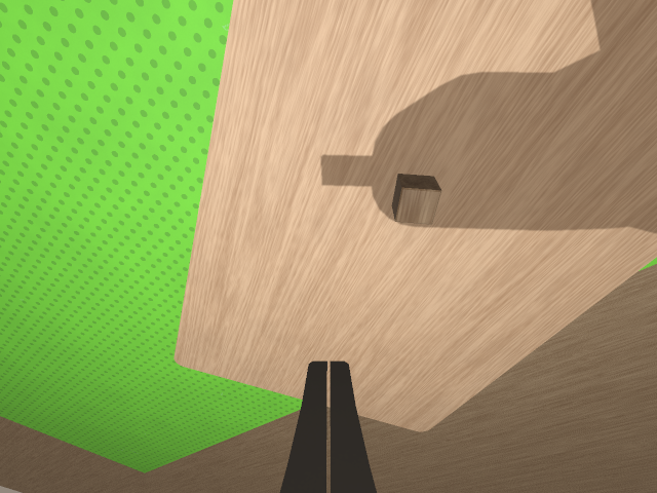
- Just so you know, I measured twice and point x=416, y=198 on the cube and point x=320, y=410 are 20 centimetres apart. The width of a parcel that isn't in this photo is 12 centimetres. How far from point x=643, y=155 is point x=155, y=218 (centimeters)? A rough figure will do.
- About 46 centimetres
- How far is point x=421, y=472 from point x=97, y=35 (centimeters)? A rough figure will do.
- About 297 centimetres
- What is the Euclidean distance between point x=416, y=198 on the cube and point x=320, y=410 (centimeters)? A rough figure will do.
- 20 centimetres
